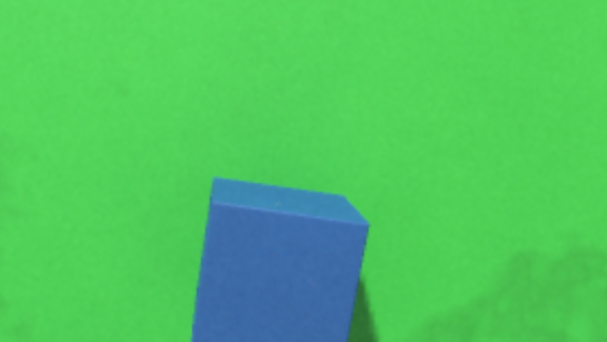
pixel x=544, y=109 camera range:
0.183 metres
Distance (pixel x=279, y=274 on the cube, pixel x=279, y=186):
0.034 metres
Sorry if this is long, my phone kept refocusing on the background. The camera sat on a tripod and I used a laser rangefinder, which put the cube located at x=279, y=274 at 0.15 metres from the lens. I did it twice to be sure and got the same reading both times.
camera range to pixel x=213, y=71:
0.174 metres
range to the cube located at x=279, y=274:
0.15 metres
